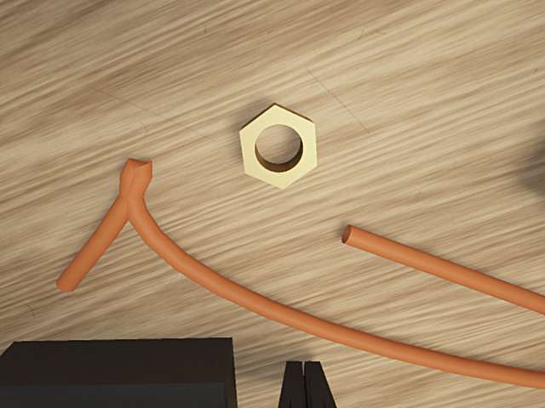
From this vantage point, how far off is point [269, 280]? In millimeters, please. Depth: 115 millimeters.
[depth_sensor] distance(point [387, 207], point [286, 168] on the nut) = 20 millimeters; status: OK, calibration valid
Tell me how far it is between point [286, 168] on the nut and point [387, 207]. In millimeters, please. It comes to 20 millimeters.
